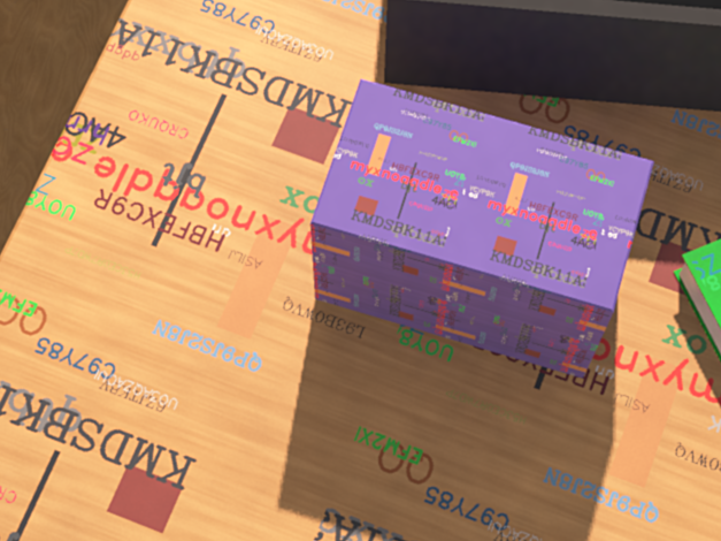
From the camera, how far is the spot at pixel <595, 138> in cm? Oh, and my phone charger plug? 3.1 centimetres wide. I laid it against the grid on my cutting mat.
about 71.2 centimeters
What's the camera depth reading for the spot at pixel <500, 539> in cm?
about 65.1 centimeters
